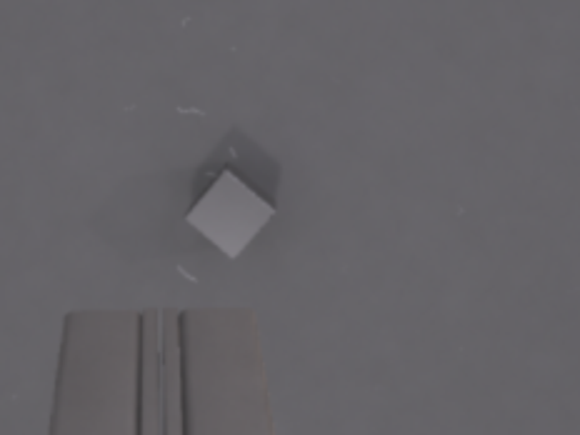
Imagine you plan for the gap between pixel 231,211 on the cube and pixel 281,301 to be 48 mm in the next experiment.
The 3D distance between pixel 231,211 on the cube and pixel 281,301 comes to 65 mm.
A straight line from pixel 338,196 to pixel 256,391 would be 268 mm long.
